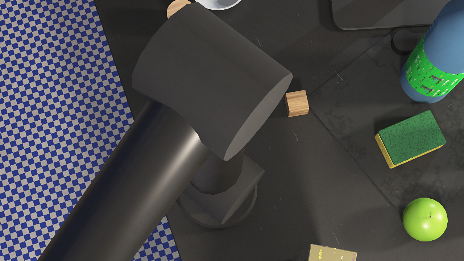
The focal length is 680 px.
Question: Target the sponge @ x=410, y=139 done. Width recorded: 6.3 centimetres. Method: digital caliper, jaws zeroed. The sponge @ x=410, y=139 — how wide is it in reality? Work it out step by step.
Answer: True size: about 6.3 cm (given)
So the width is 6.3 cm.
